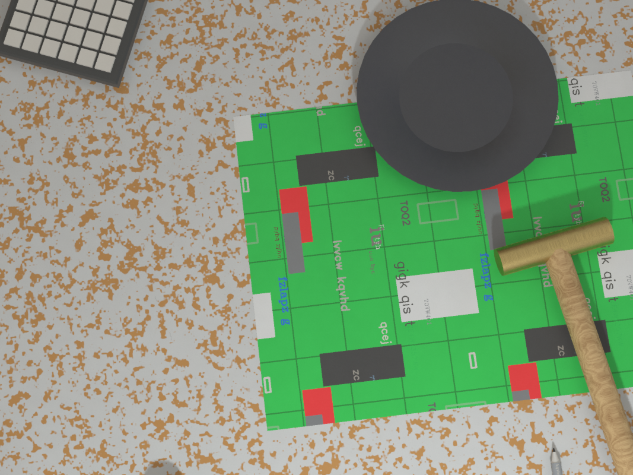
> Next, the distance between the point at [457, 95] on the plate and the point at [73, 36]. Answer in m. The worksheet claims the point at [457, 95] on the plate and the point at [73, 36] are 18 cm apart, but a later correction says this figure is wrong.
roughly 0.385 meters
